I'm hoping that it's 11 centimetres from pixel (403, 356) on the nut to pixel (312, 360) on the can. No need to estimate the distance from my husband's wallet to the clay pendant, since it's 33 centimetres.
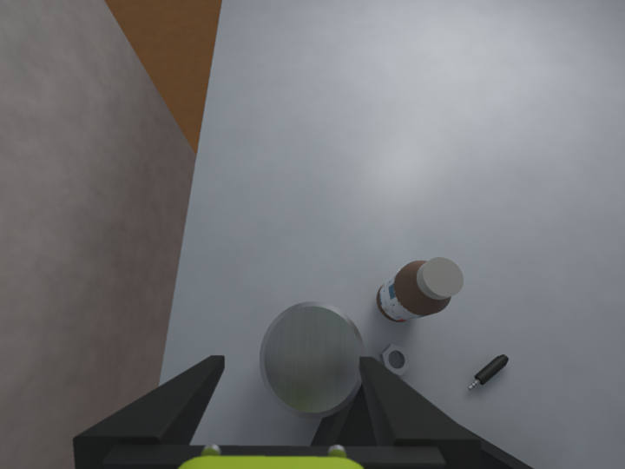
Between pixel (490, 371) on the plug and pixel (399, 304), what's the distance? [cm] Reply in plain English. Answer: Just about 13 cm.
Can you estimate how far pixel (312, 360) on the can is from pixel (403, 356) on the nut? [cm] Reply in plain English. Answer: roughly 13.7 cm
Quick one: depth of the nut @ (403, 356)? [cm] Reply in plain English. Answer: I'd estimate 27.5 cm.
